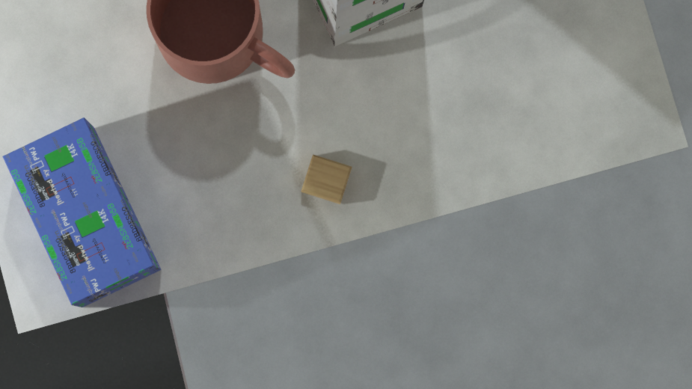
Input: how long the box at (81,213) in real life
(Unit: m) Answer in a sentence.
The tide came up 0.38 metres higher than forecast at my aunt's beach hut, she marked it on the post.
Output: I make the box at (81,213) about 0.13 metres.
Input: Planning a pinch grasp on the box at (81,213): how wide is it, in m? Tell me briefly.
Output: Somewhere near 0.07 metres.
